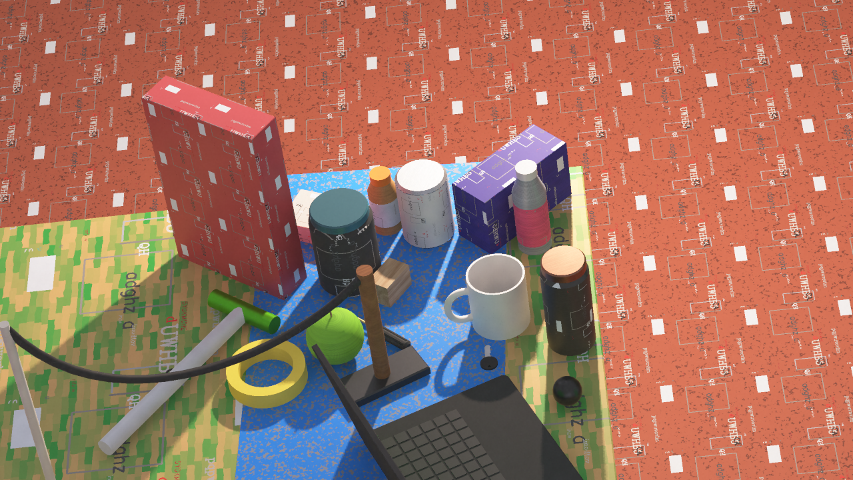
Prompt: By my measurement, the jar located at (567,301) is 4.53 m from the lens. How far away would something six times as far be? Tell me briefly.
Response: It works out to 27.18 m.

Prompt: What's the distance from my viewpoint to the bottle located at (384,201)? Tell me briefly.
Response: The camera sees the bottle located at (384,201) at a depth of 4.84 m.

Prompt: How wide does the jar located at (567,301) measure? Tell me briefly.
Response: For the jar located at (567,301), the width is 0.08 m.

